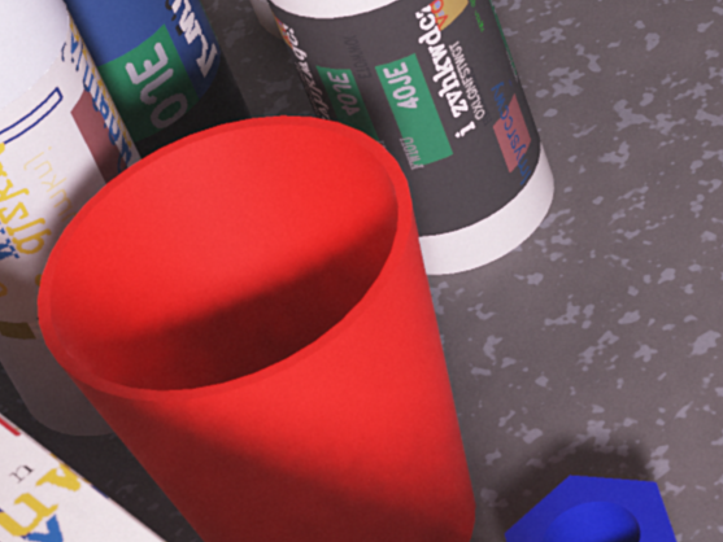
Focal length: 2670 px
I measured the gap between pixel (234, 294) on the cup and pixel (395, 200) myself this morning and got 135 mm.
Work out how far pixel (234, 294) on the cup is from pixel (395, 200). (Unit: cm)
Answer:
13.5 centimetres
